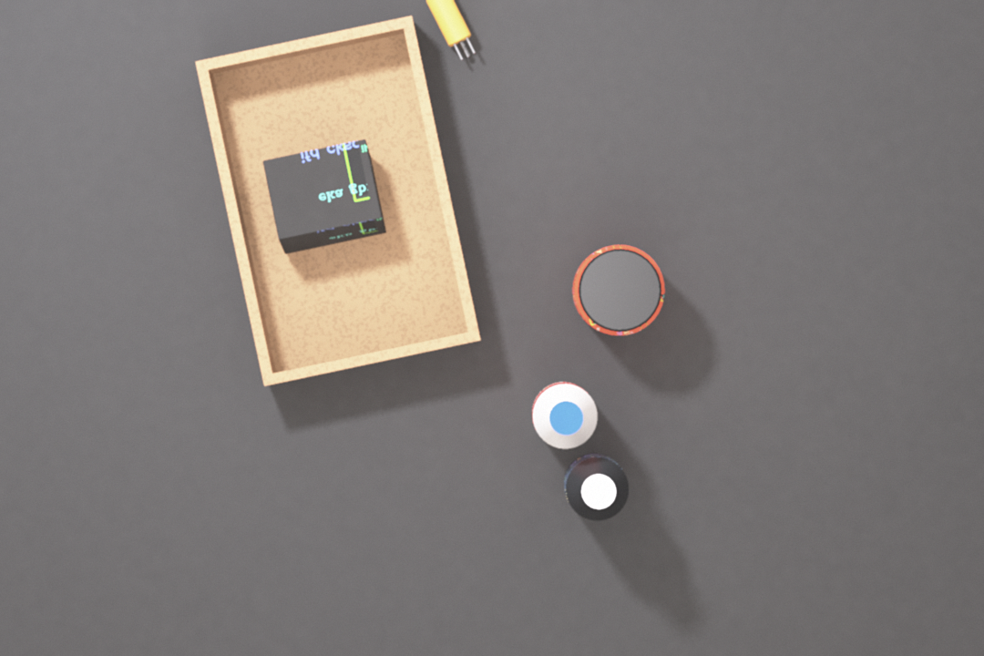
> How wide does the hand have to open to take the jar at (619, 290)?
0.08 metres.
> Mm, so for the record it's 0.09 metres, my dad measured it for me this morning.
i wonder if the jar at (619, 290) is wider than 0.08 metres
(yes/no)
Yes.
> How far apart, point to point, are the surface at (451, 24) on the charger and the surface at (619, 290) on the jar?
0.33 metres.
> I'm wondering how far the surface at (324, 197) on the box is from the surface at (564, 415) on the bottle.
0.34 metres.
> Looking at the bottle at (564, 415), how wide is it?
0.07 metres.
